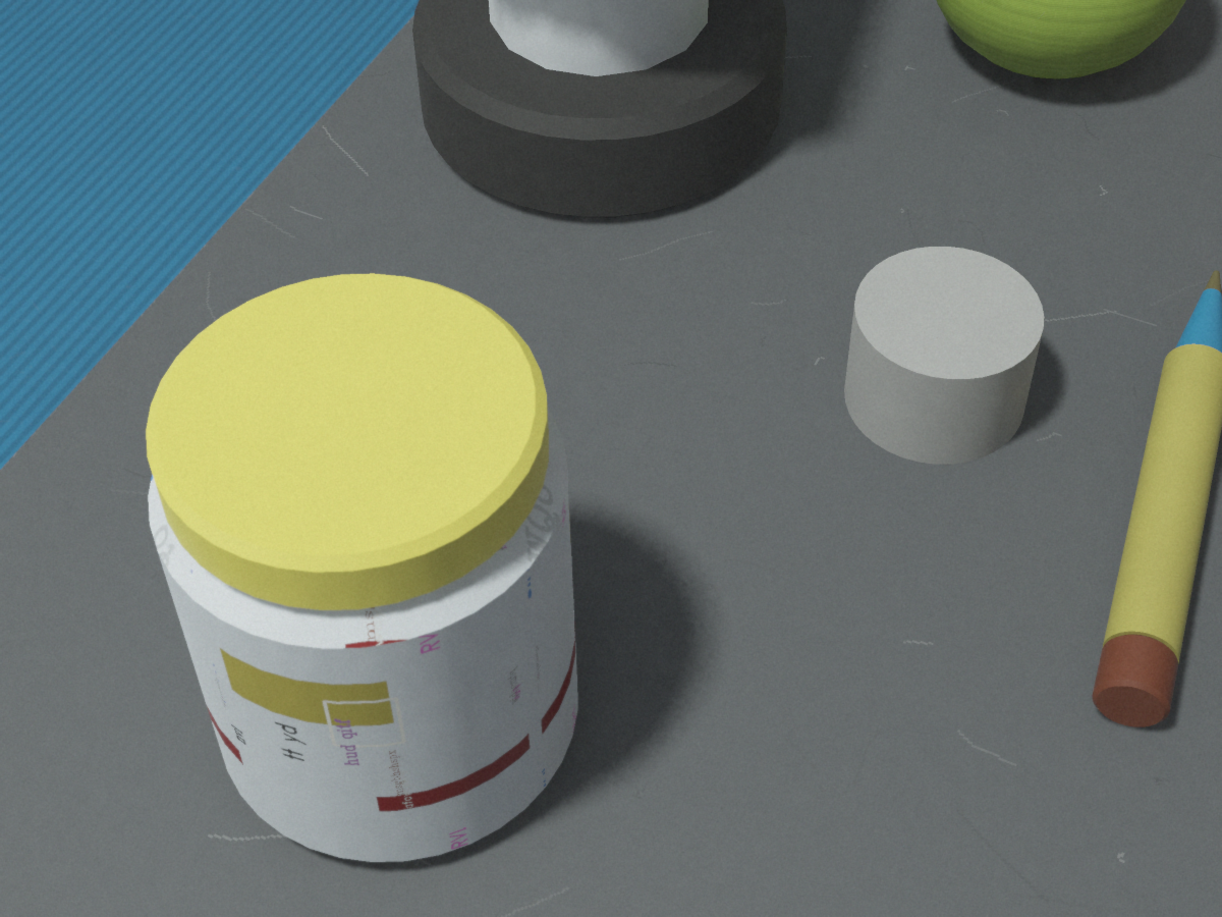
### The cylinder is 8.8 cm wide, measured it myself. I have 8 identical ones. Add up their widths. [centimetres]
It works out to 70.4 cm.

